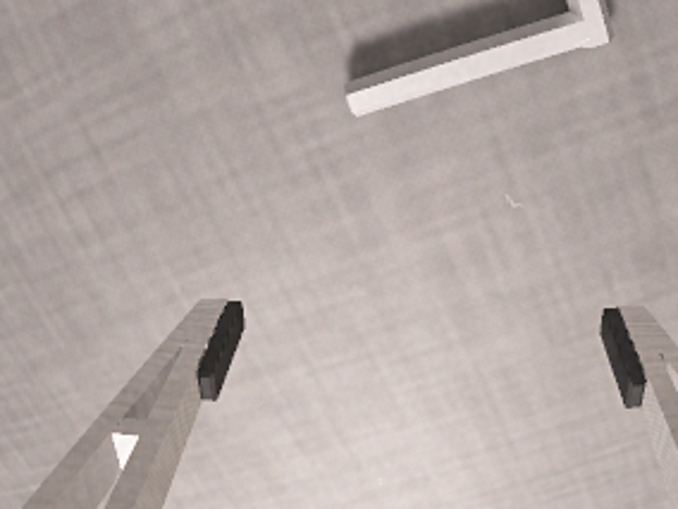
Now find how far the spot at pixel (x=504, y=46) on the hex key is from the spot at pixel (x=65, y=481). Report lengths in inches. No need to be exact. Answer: Around 6 in
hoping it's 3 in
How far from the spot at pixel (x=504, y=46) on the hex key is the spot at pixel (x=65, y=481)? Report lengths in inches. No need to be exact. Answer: Around 6 in
